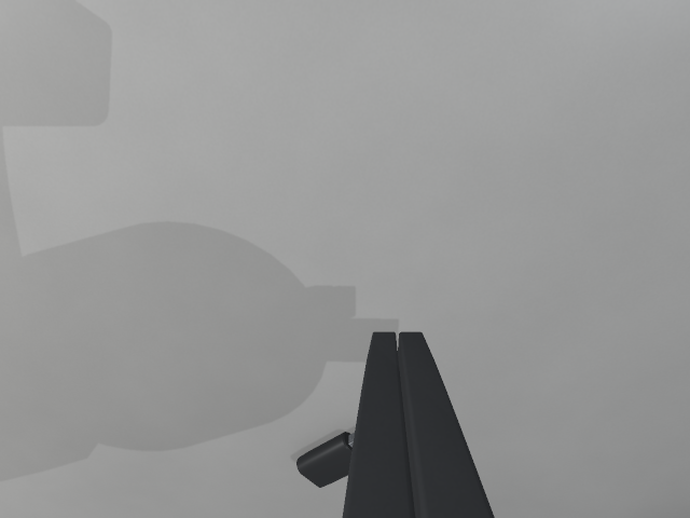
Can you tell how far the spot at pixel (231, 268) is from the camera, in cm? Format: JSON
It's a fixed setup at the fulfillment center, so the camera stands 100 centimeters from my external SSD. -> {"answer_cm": 14.6}
